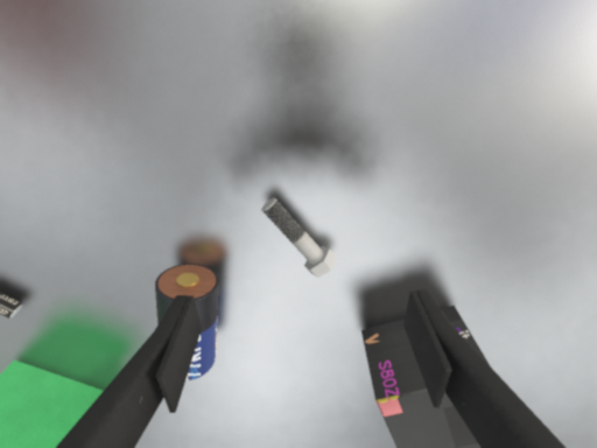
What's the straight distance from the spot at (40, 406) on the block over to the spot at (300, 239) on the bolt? That's roughly 21.2 cm.
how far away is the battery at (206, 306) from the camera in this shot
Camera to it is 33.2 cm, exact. From what you told me, 33.2 cm.
